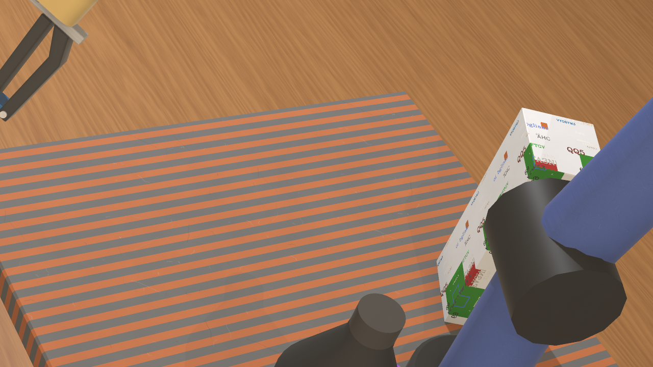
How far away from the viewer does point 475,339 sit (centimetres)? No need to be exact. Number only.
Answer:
108
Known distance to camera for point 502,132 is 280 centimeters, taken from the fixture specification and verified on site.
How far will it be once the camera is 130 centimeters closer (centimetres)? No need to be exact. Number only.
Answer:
150
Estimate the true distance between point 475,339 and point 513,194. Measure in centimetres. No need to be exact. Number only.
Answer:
13
